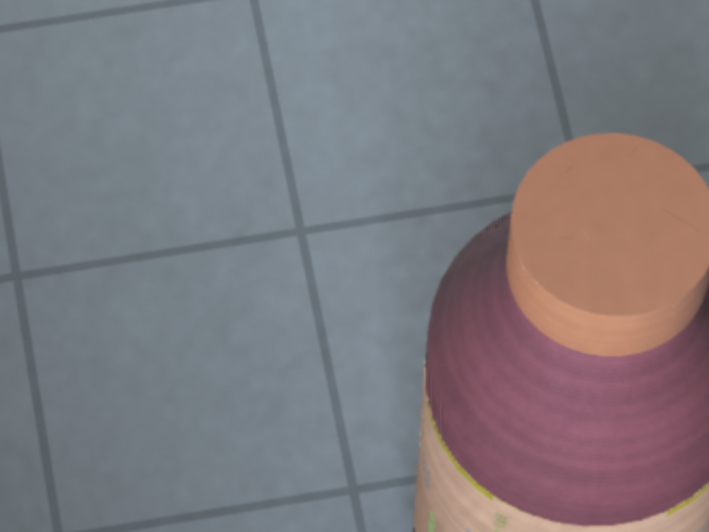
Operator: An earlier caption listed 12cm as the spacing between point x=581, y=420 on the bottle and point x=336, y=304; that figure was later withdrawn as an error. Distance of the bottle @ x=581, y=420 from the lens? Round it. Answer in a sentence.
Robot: The z-distance from the camera to the bottle @ x=581, y=420 is 51cm.
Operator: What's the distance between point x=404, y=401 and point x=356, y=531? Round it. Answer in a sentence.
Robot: A string stretched from point x=404, y=401 to point x=356, y=531 would measure 3cm.
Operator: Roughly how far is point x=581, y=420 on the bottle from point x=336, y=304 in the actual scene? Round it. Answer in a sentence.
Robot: As the crow flies, point x=581, y=420 on the bottle to point x=336, y=304 is 13cm.
